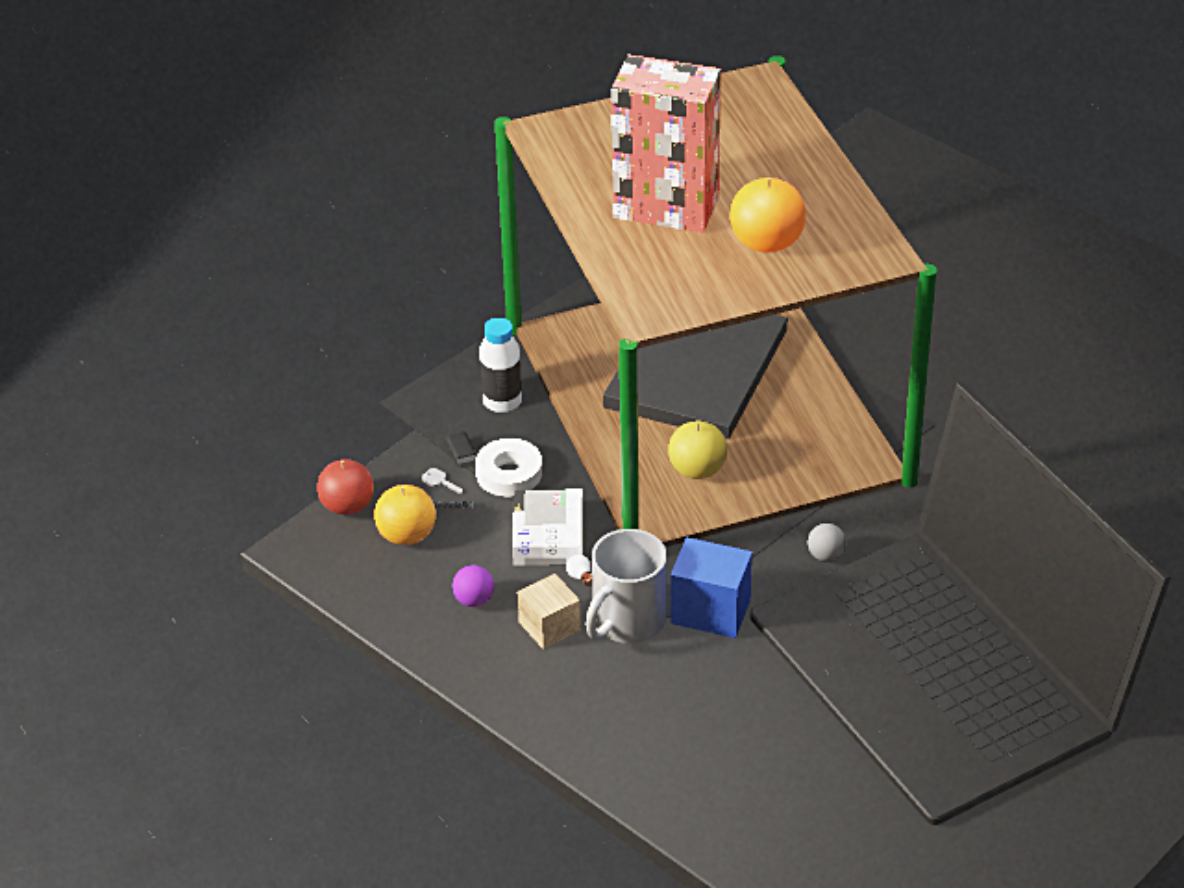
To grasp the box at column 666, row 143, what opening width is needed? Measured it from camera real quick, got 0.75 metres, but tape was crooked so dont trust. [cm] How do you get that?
Depth ≈ 254.5 cm
Edge pixels: (614, 143), (719, 145)
Apparent size = √((719 − 614)² + (145 − 143)²) = 105 px
Focal length ≈ 2530 px
Actual size = depth × apparent size / focal length = 254.5 × 105 / 2530 = 10.6 cm
